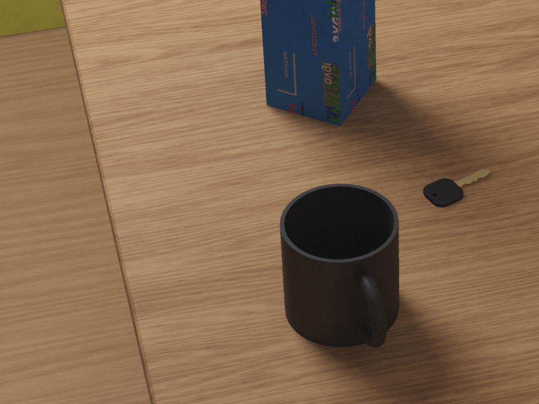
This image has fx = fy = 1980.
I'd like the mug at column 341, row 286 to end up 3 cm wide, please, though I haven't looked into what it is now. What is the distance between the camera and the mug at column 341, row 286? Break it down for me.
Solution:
Actual size ≈ 8.0 cm
Endpoints: (282, 265), (398, 265)
Size in the image = 398 − 282 = 116 px
Depth = focal length × actual size / size in the image = 1980 × 8.0 / 116 = 136.6 cm
